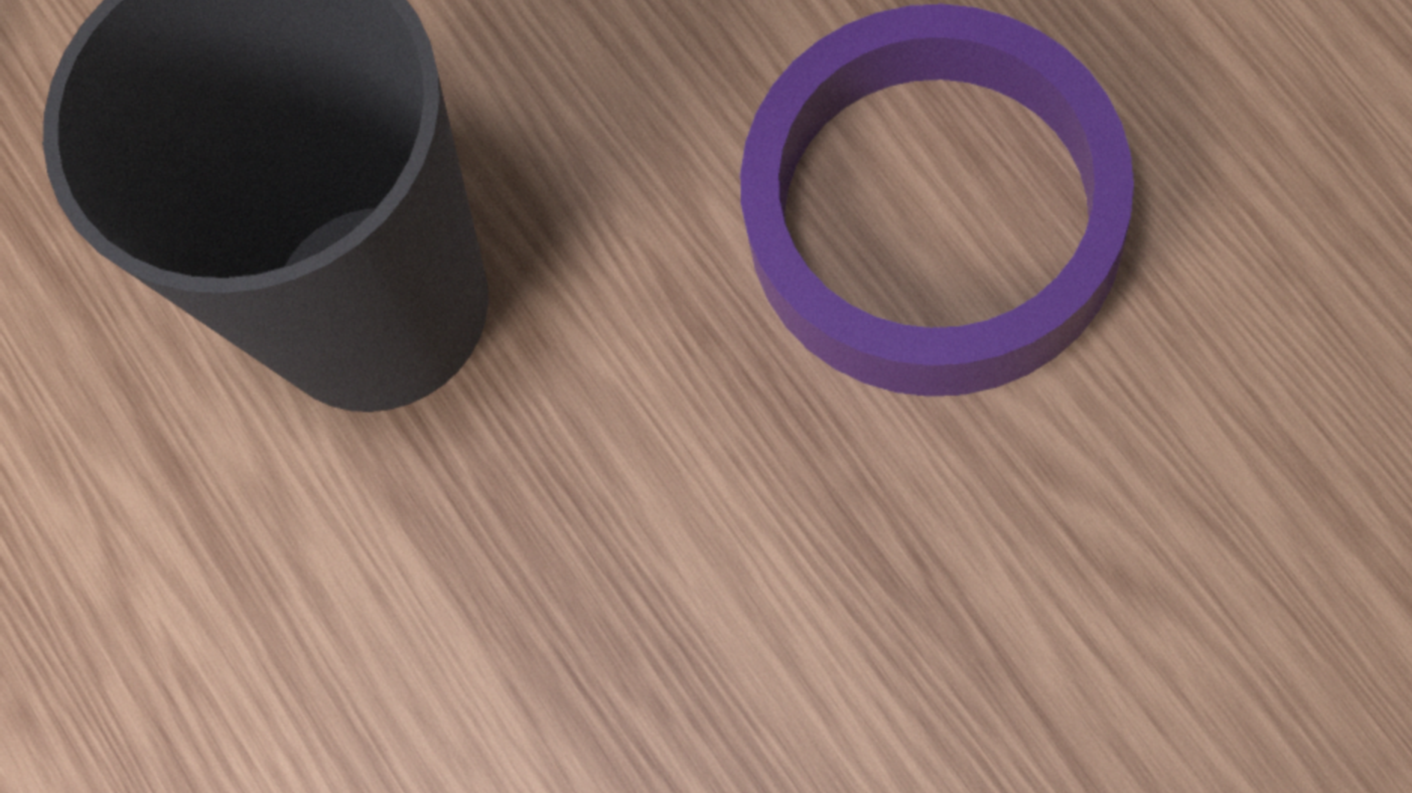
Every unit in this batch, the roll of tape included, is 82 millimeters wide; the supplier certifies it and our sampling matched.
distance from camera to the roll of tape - 487 millimeters.
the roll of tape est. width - 82 millimeters.
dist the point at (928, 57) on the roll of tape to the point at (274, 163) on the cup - 141 millimeters.
